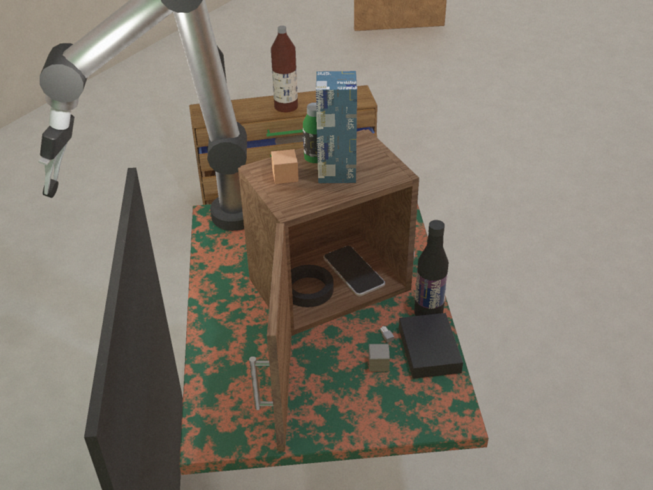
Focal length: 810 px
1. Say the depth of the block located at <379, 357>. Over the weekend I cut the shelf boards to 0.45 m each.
1.52 m
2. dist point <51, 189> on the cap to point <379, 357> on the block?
0.84 m
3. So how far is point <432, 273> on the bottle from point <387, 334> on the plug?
0.16 m
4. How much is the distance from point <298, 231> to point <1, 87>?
2.42 m
